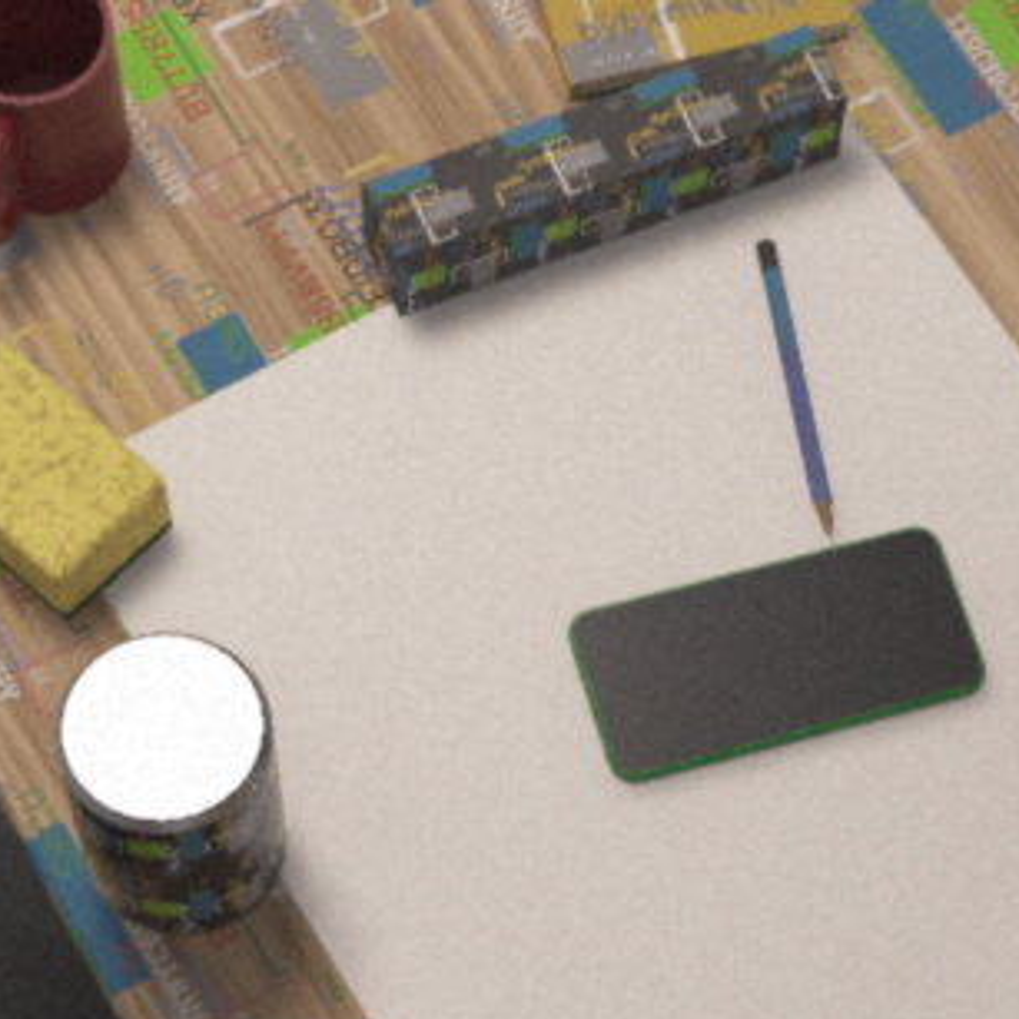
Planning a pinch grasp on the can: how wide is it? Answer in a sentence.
I'd estimate 0.07 m.
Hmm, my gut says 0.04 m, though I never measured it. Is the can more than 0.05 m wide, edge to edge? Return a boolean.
true
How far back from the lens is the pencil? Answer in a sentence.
It's 1.39 m away.
